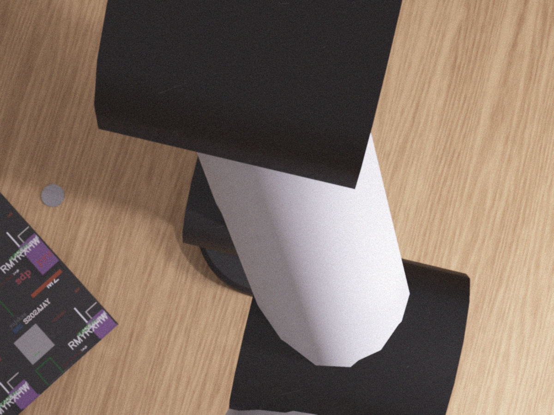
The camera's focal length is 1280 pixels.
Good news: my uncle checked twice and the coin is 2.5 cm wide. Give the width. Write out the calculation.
True size = 2.5 cm, as given
Answer: 2.5 cm
